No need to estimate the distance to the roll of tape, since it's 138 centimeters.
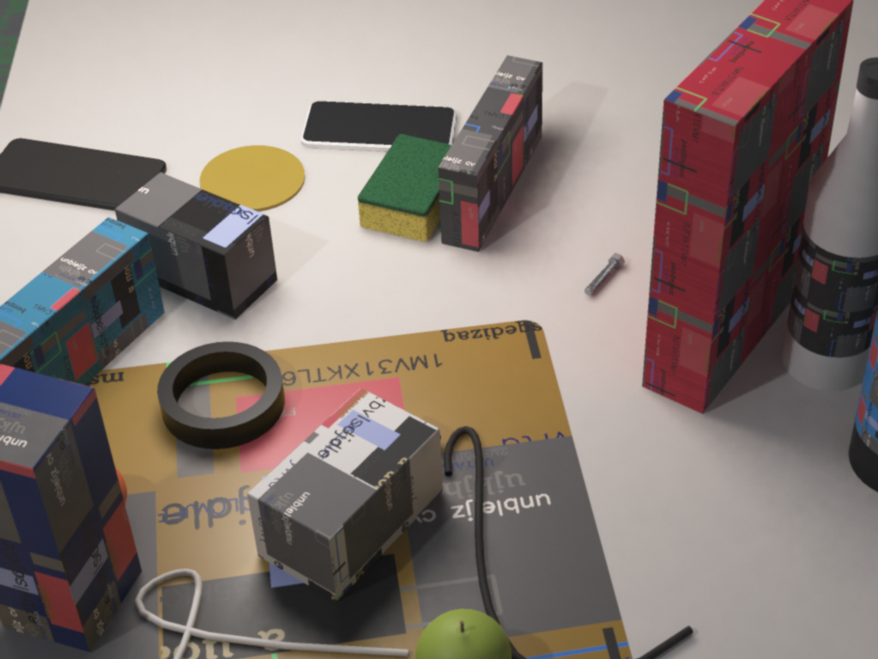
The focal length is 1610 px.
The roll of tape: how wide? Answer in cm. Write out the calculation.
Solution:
Distance from the camera ≈ 138.0 cm (from the question)
Endpoints: (160, 405), (283, 385)
Size in pixels = √((283 − 160)² + (405 − 385)²) = 125 px
True size = distance from the camera × size in pixels ÷ focal length = 138.0 × 125 ÷ 1610 = 10.7 cm
